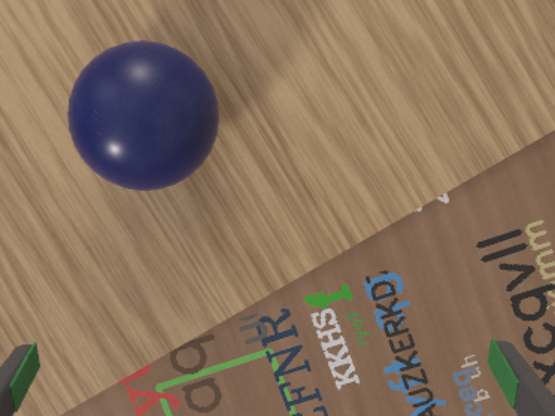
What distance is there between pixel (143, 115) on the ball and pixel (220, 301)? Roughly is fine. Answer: I'd say 10 cm.
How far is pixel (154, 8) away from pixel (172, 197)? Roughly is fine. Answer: The distance is about 8 cm.
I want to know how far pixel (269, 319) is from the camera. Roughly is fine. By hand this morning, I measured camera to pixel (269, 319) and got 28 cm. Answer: It's 28 cm.
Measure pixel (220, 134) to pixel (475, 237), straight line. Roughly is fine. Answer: It comes to 12 cm.
